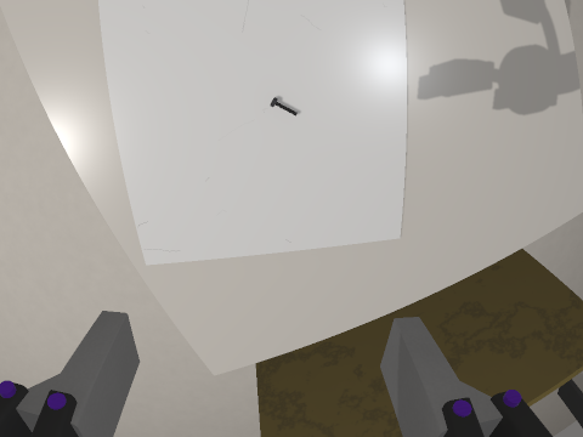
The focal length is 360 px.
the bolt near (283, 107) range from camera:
338 mm
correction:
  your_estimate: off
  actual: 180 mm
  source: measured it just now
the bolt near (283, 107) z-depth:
180 mm
